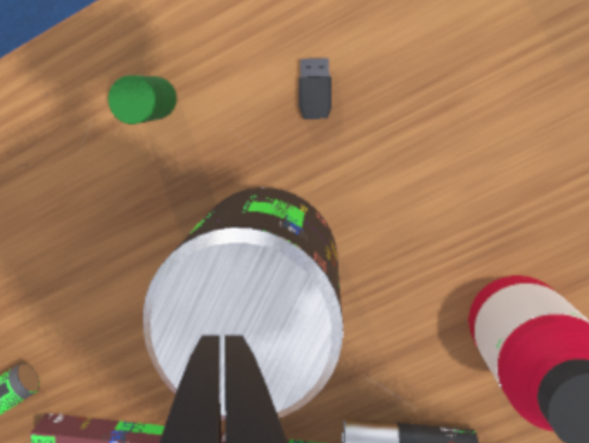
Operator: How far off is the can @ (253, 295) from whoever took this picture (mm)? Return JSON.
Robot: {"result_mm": 243}
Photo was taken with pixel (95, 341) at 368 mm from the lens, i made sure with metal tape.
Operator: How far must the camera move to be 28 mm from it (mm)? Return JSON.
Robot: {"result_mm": 340}
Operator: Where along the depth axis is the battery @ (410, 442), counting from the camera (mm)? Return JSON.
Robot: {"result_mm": 352}
